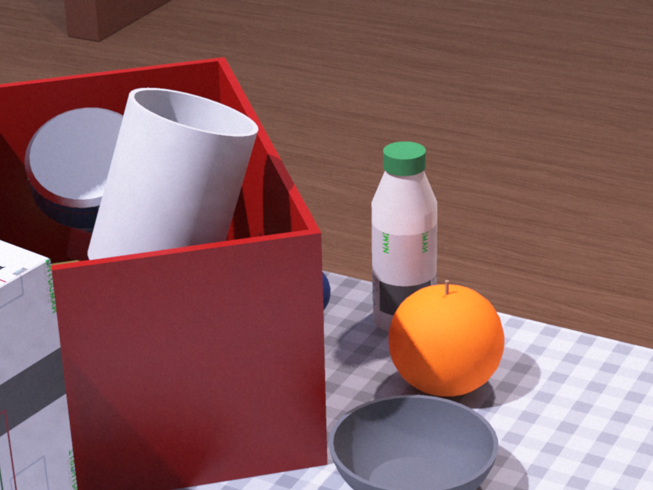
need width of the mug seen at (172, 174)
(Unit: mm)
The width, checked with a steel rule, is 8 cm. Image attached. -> 80mm.
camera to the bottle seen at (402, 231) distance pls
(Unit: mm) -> 1120mm.
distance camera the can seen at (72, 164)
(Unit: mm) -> 1084mm.
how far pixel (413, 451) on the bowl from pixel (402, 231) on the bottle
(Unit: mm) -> 171mm.
